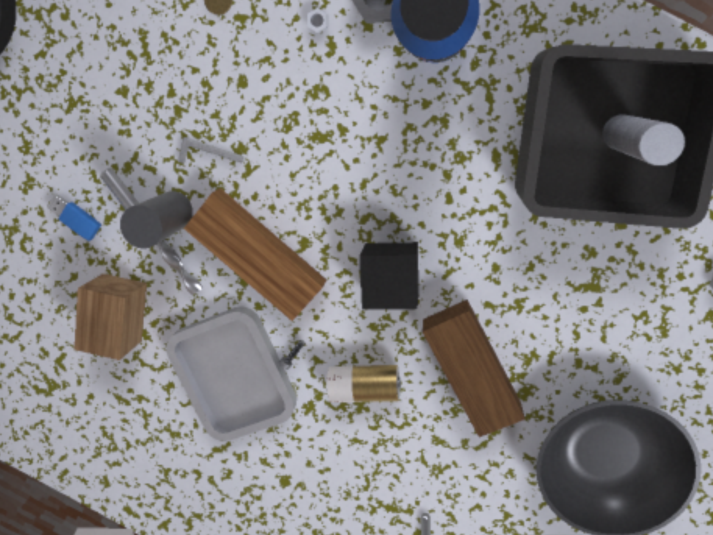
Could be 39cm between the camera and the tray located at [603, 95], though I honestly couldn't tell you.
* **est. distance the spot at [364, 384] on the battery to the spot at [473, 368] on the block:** 8cm
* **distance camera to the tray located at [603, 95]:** 43cm
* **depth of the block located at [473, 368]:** 46cm
